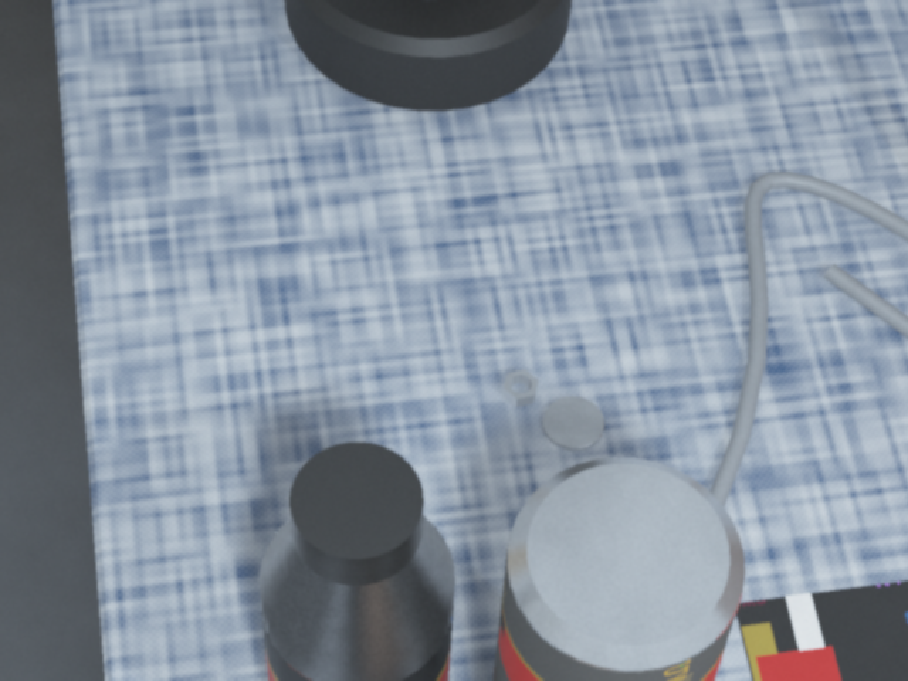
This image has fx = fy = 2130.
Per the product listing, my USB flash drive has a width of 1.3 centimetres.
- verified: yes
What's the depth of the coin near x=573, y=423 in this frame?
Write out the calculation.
Physical span ~ 1.8 cm
Endpoints: (544, 423), (603, 423)
Span in the image = 603 - 544 = 59 px
Distance from the camera = focal length * physical span / span in the image = 2130 * 1.8 / 59 = 65.0 cm
